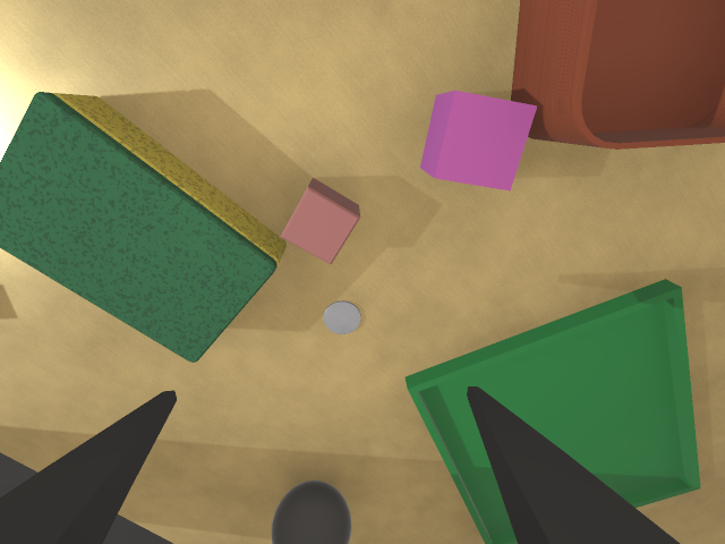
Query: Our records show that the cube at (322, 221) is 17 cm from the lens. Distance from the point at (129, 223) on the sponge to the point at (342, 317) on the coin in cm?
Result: 11.9 centimeters
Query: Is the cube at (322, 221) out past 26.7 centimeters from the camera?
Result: No
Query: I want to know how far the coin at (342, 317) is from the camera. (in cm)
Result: 22 centimeters
